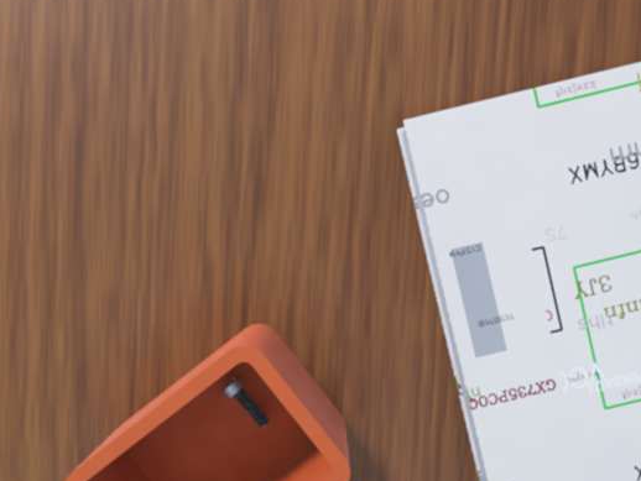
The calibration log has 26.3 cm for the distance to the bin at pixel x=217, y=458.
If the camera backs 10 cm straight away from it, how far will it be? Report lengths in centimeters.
36.3 cm
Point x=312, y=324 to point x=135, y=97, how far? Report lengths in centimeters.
13 cm
